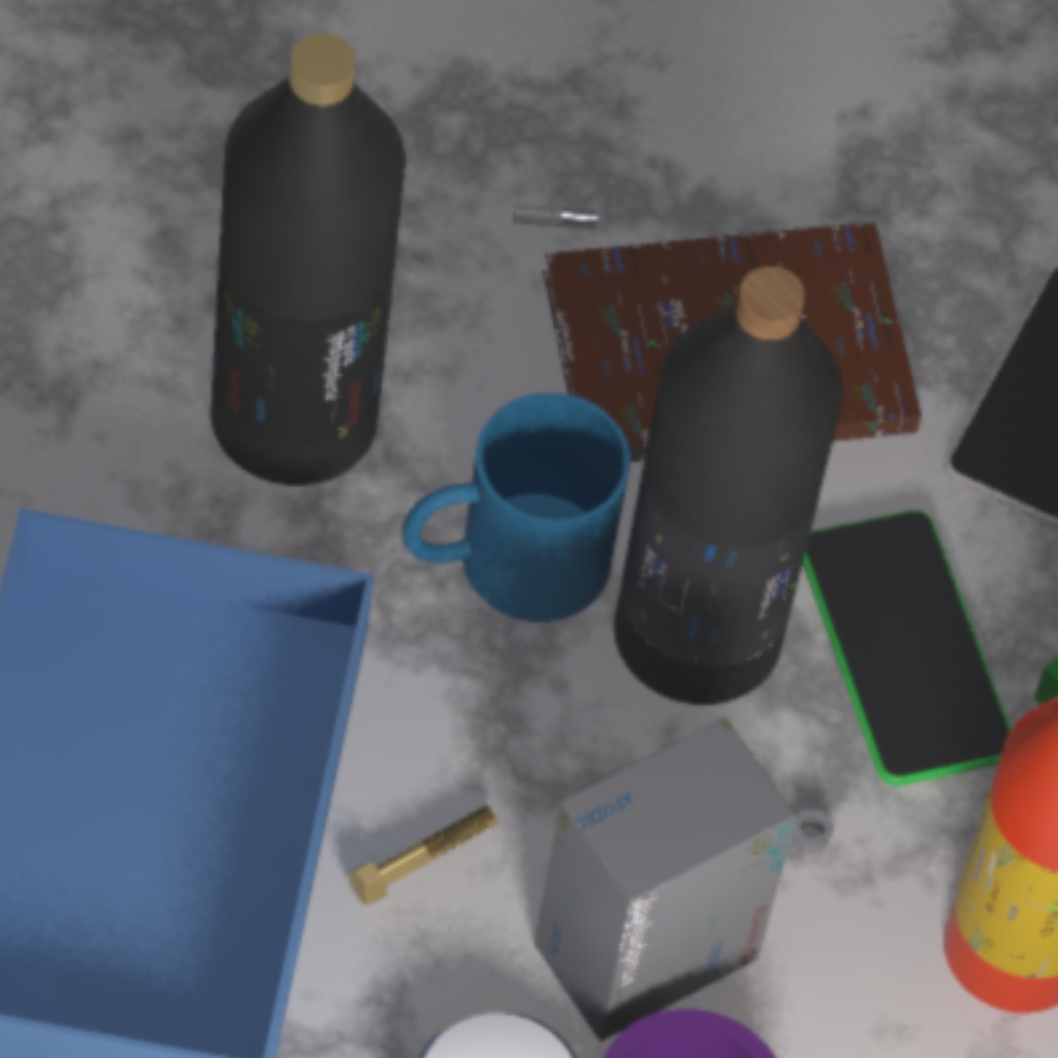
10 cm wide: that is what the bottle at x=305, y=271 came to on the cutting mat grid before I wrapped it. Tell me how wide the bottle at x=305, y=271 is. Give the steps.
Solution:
Real size ≈ 10.0 cm (from the question)
So the width is 10.0 cm.
